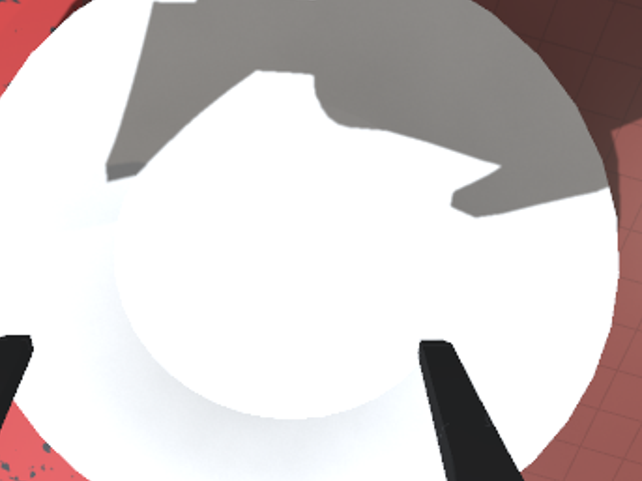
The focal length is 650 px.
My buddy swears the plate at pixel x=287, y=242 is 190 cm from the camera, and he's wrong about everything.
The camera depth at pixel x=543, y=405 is 17.8 cm.
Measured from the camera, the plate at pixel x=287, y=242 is 17.4 cm away.
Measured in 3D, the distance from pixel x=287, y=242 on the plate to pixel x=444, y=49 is 6.4 cm.
